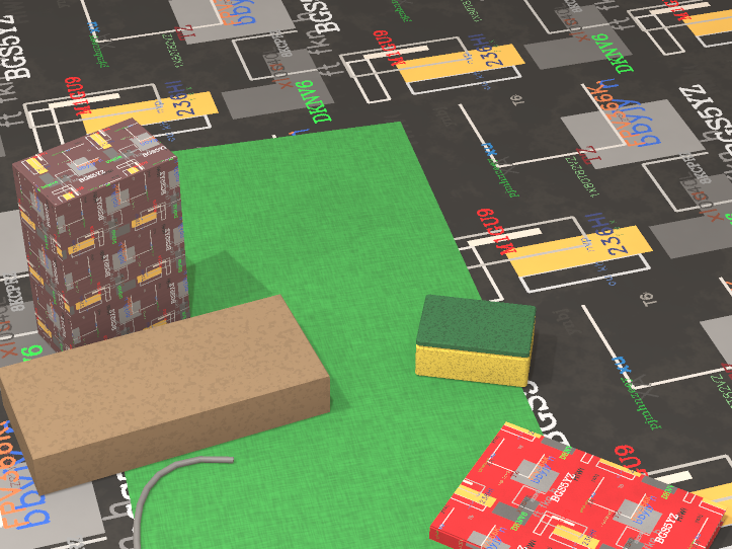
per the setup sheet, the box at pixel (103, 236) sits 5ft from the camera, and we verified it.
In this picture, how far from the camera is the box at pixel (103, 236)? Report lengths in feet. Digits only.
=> 5
